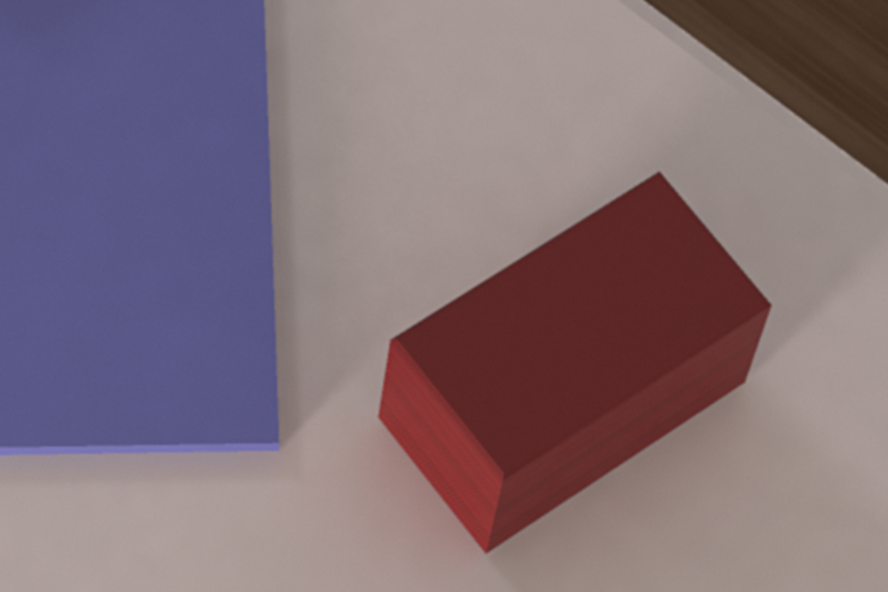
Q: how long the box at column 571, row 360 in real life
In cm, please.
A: around 6.8 cm
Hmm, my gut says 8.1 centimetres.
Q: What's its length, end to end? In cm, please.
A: around 6.8 cm
